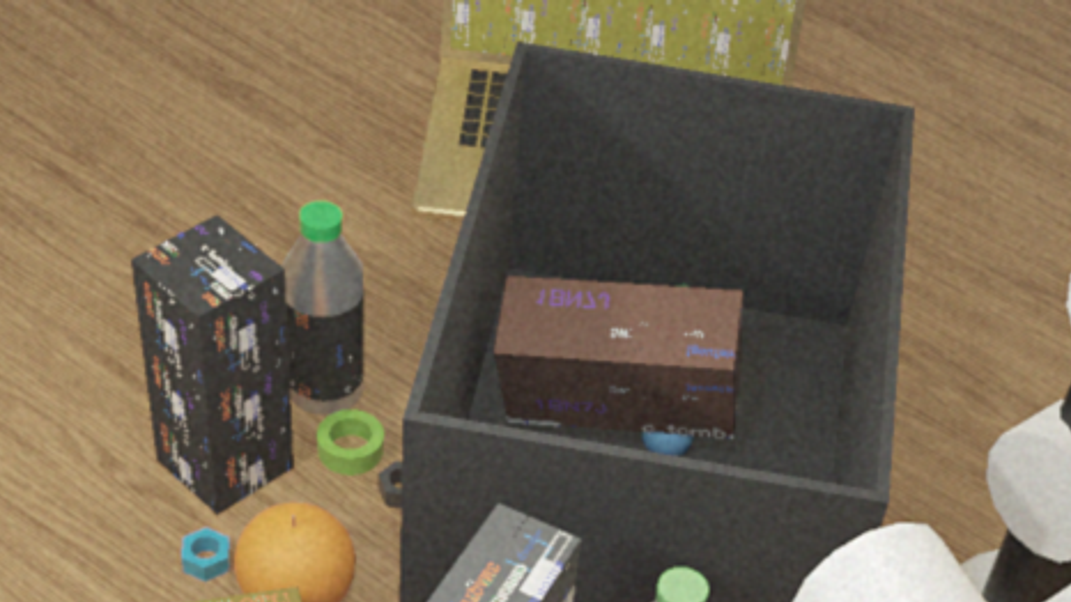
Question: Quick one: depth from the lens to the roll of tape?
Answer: 1.43 meters

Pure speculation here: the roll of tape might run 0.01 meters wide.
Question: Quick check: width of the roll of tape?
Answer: 0.05 meters

